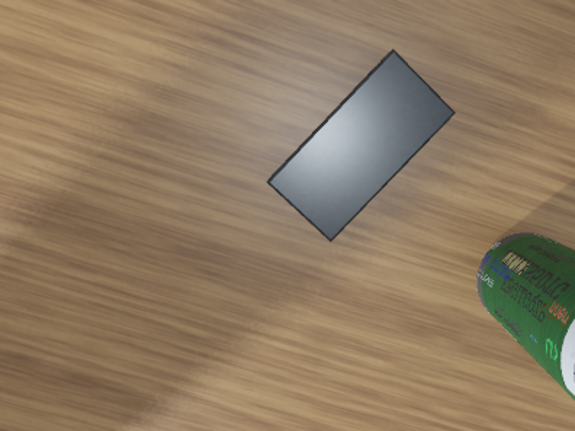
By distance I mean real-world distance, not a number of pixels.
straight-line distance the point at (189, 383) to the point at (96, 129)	0.15 m
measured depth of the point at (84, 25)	0.3 m
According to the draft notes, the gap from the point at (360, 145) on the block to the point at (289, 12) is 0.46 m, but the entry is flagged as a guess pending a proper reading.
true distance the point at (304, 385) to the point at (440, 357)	0.08 m
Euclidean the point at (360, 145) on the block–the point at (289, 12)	0.08 m
